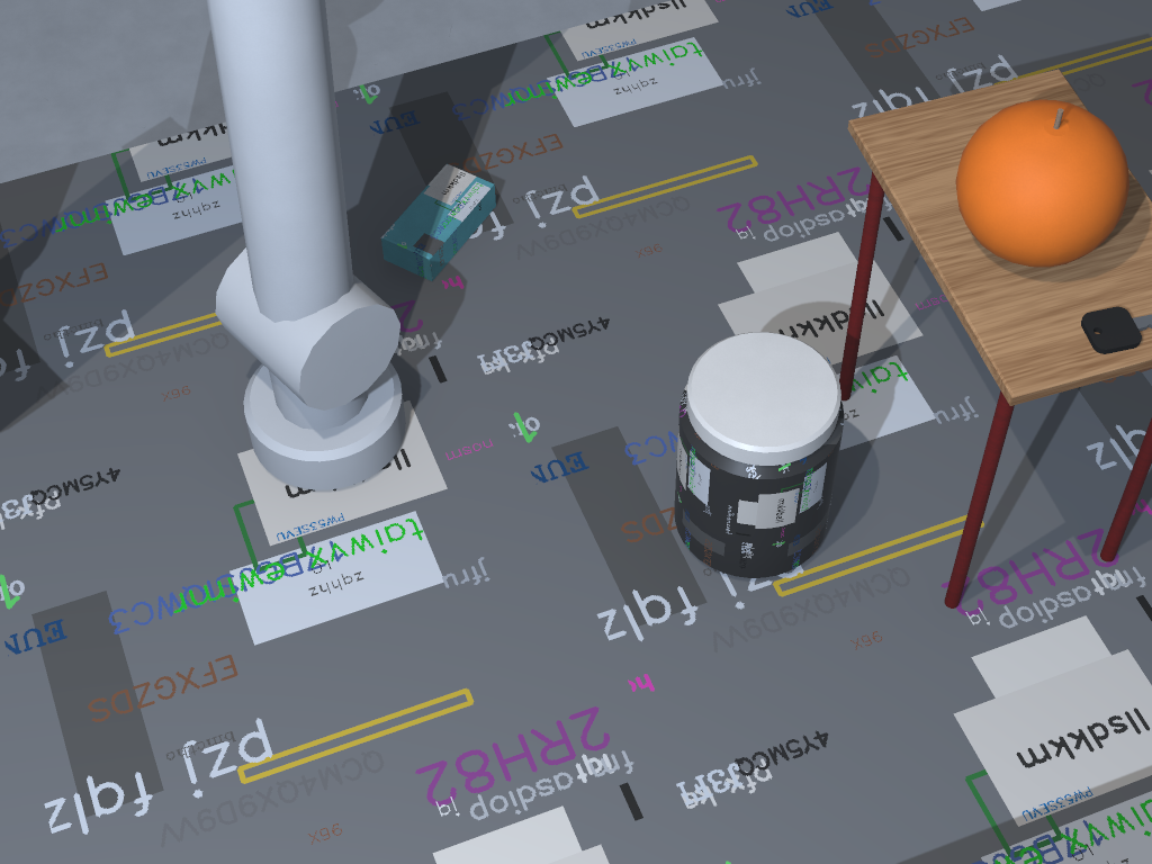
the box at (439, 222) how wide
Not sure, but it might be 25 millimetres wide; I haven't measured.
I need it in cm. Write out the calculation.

Depth ≈ 117.6 cm
Edges: (414, 200), (463, 242)
Apparent size = √((463 − 414)² + (242 − 200)²) = 65 px
Focal length ≈ 1920 px
True size = depth × apparent size / focal length = 117.6 × 65 / 1920 = 4.0 cm
